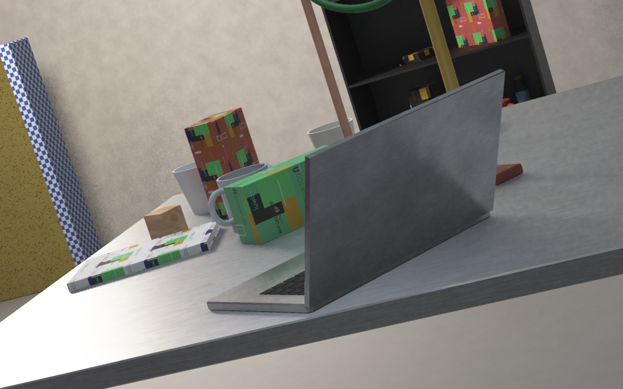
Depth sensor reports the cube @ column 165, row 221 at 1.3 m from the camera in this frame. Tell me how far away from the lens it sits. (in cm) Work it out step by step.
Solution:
Depth = 130.0 cm, as given
No estimate is needed, so the answer is 130.0 cm.
